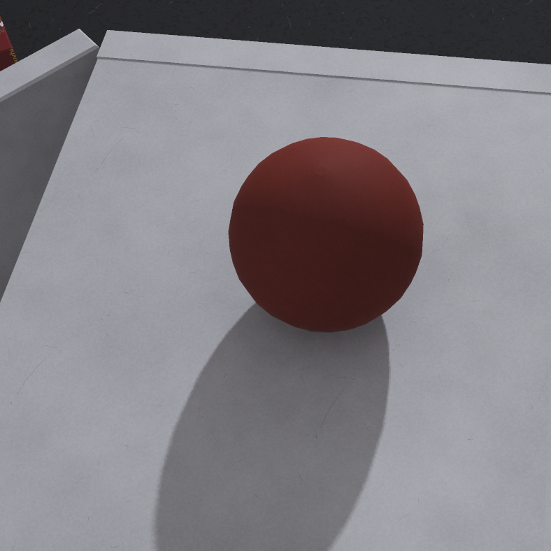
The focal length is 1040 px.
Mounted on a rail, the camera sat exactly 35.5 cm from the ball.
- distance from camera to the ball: 35.5 cm
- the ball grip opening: 7 cm
